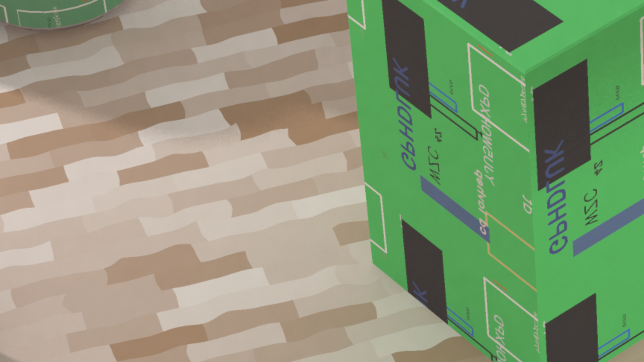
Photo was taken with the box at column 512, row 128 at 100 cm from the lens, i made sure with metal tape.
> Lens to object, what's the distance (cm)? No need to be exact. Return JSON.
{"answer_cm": 100}
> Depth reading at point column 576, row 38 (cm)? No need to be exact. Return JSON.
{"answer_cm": 99}
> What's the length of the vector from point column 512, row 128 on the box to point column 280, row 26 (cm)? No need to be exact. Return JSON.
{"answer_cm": 25}
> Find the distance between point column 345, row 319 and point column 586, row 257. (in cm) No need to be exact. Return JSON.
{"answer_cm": 10}
